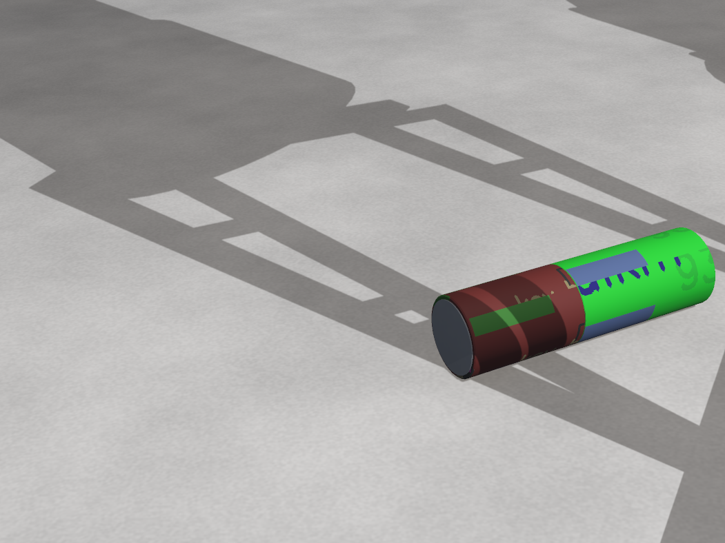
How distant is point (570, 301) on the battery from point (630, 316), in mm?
13
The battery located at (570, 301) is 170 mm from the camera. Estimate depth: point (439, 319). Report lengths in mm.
172
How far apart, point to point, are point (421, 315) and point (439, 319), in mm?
18
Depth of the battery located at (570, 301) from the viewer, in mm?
170
